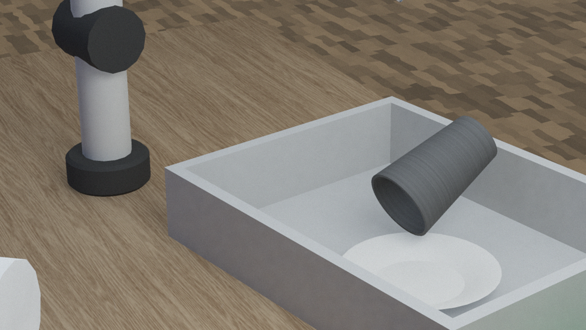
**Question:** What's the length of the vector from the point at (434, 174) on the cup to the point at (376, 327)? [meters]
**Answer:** 0.207 m

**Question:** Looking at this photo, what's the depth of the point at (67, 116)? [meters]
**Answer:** 1.645 m

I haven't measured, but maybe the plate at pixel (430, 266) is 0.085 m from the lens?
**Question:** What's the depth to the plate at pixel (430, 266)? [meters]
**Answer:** 1.267 m

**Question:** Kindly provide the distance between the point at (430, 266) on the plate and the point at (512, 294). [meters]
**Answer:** 0.192 m

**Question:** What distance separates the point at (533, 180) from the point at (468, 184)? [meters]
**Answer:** 0.079 m

